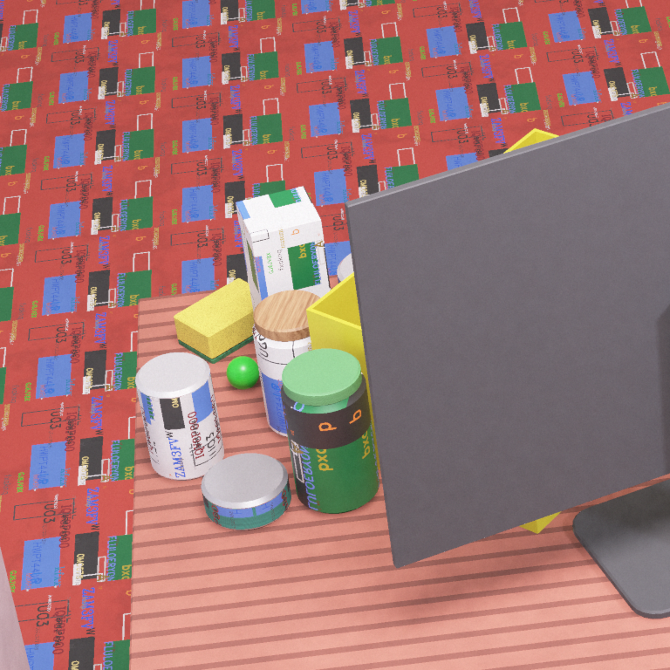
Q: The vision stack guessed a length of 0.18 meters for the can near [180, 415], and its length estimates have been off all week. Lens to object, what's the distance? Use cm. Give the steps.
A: Real span ≈ 12.7 cm
Edge pixels: (168, 353), (192, 479)
Apparent span = sqrt((192 - 168)^2 + (479 - 353)^2) = 128 px
Focal length ≈ 2690 px
Distance = focal length * real span / apparent span = 2690 * 12.7 / 128 = 266.9 cm
